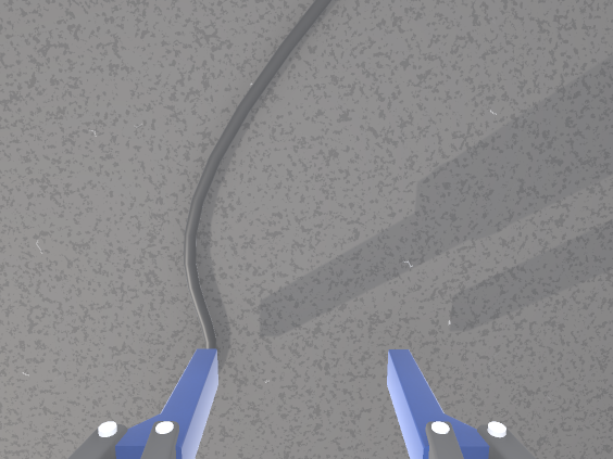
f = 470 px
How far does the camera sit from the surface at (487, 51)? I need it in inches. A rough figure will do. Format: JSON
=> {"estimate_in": 7}
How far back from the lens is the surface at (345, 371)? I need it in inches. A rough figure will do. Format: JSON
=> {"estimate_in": 8}
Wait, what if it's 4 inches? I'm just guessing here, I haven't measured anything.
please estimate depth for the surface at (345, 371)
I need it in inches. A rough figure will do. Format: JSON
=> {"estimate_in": 8}
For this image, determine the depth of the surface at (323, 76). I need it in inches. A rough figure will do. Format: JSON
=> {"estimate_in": 7}
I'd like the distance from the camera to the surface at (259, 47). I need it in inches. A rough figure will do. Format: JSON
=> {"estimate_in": 7}
